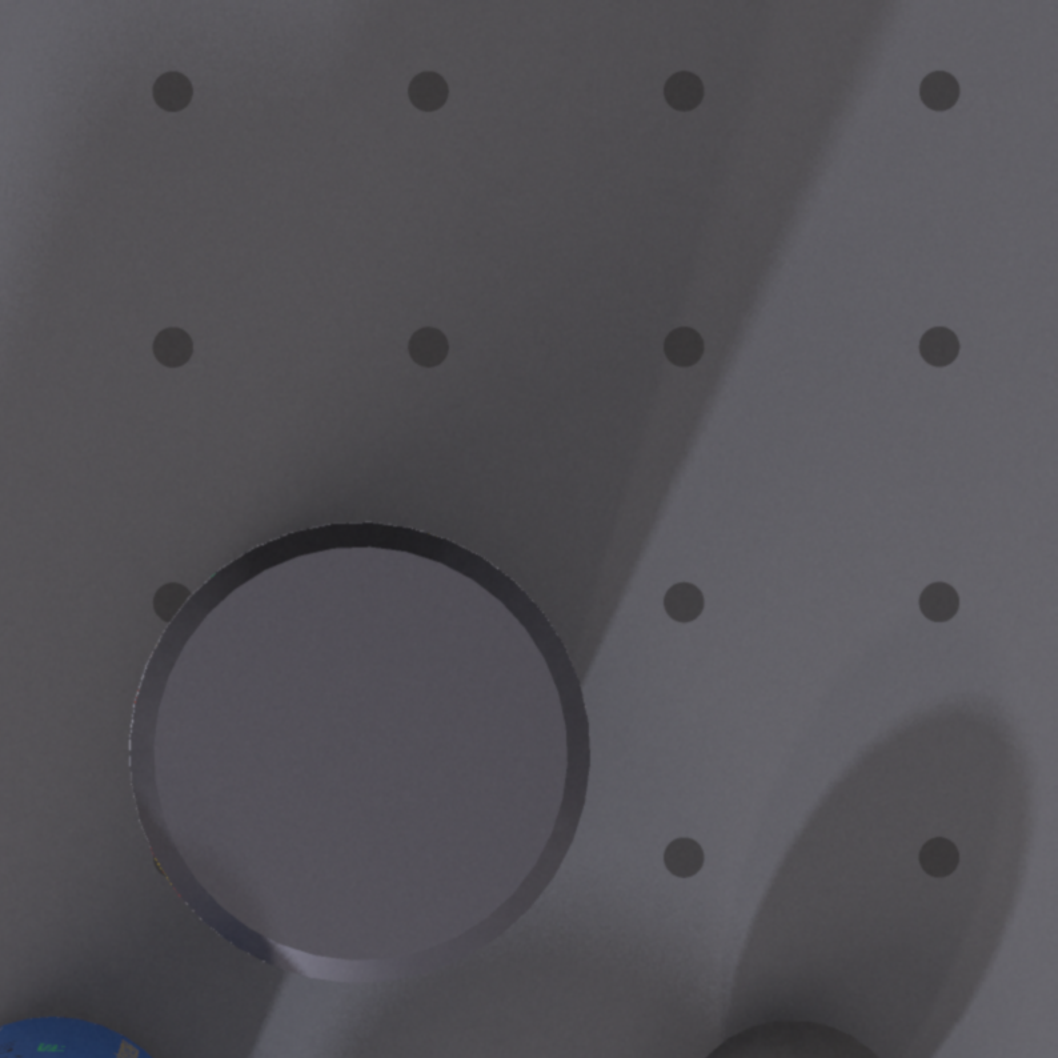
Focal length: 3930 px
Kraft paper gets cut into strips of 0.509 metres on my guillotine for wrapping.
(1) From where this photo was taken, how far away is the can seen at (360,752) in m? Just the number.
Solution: 0.626
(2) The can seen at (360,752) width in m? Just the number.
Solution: 0.074
